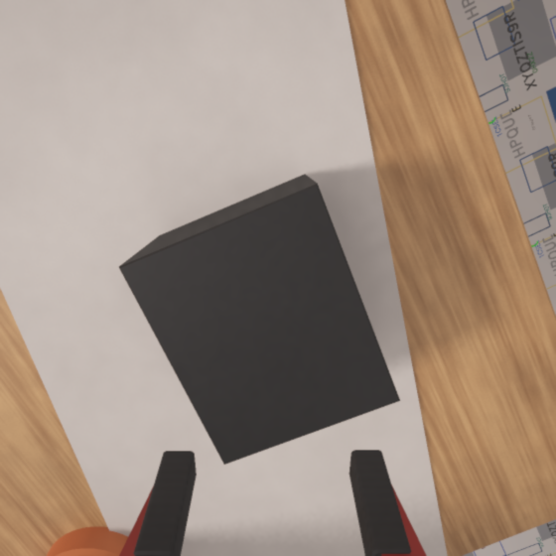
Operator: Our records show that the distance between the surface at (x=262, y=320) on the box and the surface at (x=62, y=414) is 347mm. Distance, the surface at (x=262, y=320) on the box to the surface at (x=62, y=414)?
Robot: It's 347mm.
